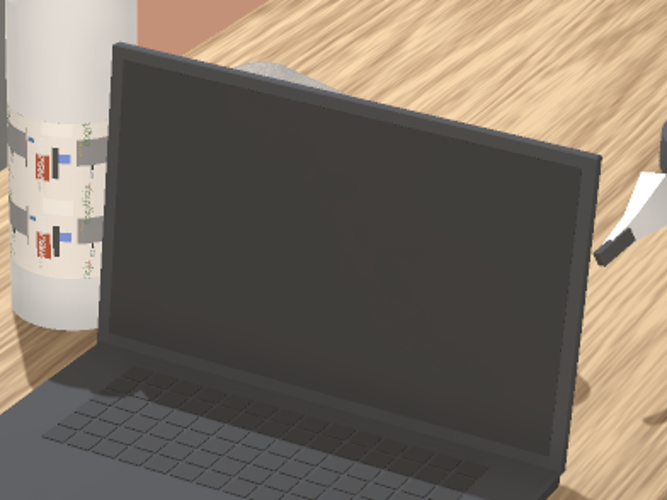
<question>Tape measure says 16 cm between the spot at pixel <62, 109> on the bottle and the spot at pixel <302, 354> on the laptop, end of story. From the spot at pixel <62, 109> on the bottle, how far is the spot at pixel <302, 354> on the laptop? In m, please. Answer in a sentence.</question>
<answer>A straight line from the spot at pixel <62, 109> on the bottle to the spot at pixel <302, 354> on the laptop would be 0.16 m long.</answer>
